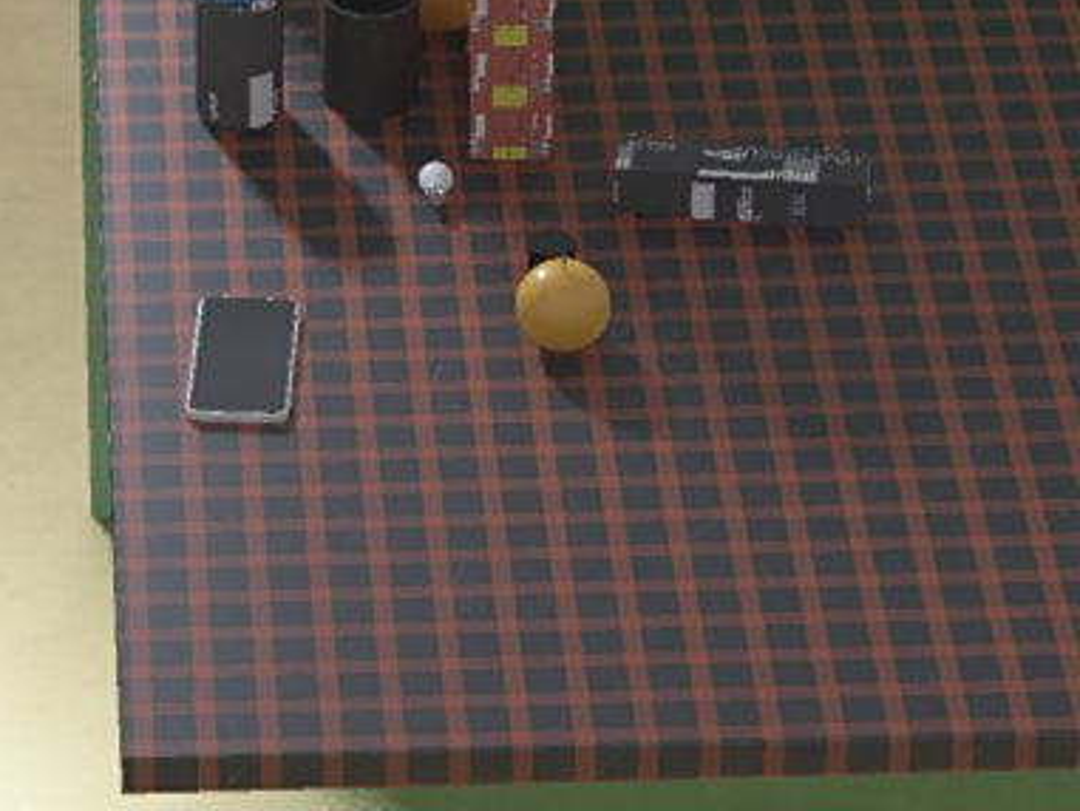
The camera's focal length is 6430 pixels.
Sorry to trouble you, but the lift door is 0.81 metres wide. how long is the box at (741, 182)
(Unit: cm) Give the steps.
Depth ≈ 462.0 cm
Edge pixels: (617, 173), (869, 191)
Size in the image = √((869 - 617)² + (191 - 173)²) = 253 px
Actual size = depth × size in the image / focal length = 462.0 × 253 / 6430 = 18.2 cm
